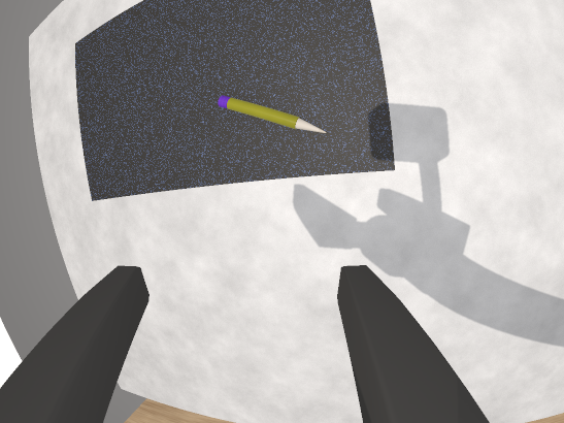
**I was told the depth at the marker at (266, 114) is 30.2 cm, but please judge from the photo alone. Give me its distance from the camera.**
26.1 cm

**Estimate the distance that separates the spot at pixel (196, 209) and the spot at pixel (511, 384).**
43.5 cm

